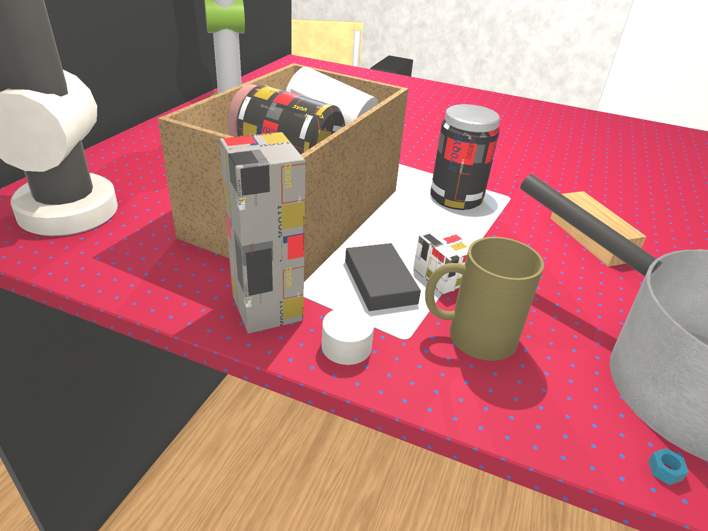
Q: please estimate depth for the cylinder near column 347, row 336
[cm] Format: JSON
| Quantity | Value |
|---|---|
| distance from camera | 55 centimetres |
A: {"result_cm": 55}
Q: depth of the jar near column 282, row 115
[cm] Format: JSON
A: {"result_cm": 65}
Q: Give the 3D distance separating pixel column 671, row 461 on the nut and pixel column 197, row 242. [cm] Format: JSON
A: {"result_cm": 59}
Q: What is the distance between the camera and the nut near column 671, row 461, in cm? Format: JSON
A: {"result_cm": 48}
